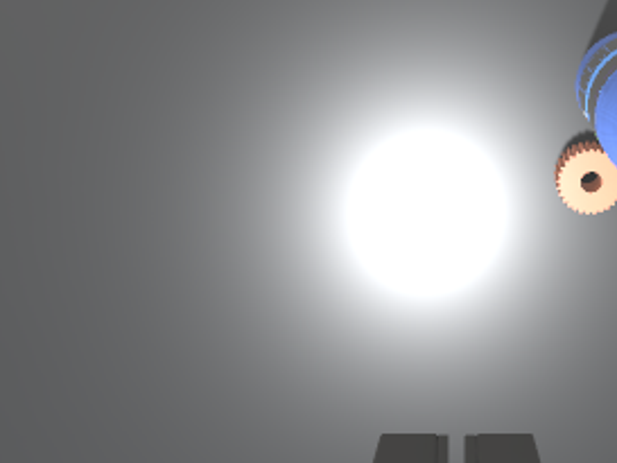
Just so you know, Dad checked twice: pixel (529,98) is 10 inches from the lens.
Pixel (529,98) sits 10 inches from the camera.
